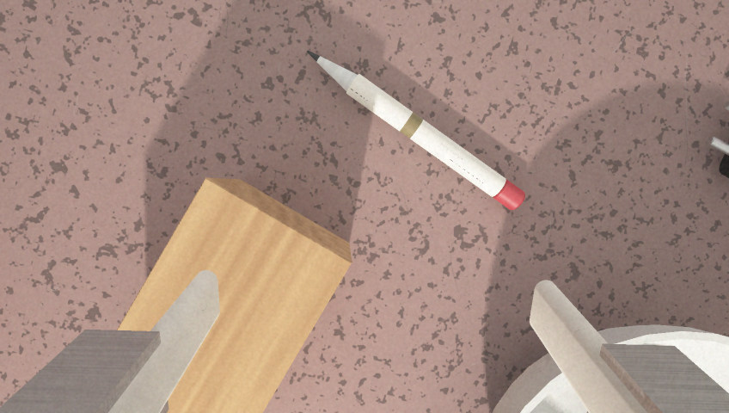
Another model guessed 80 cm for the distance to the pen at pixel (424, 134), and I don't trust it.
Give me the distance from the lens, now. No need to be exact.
about 20 cm

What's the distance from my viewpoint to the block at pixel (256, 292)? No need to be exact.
about 16 cm

